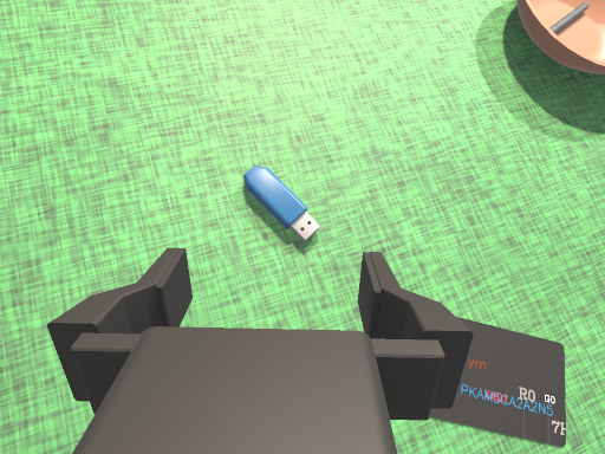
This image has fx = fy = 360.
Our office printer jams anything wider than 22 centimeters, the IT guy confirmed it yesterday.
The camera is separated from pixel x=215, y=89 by 22.3 centimeters.
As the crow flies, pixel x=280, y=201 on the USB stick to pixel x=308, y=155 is 4.1 centimeters.
